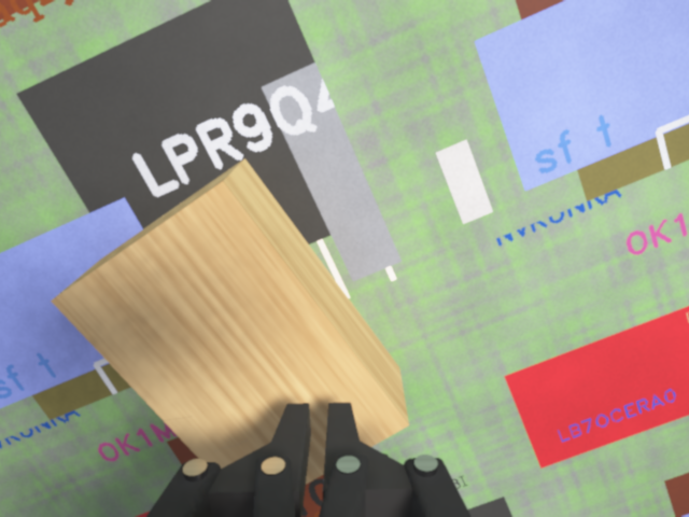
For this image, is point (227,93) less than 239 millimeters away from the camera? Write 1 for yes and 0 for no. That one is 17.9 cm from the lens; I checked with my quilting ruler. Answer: 1
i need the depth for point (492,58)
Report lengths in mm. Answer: 175
